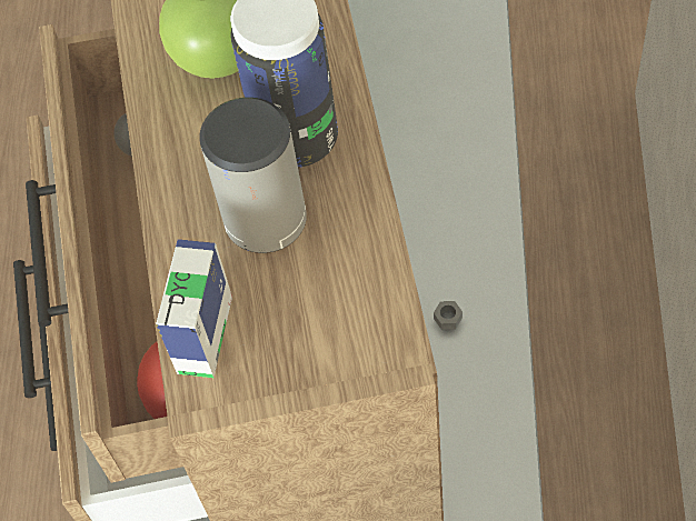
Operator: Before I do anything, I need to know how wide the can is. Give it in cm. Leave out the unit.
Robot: 6.4
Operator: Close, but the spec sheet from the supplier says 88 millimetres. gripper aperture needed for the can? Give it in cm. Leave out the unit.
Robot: 8.8
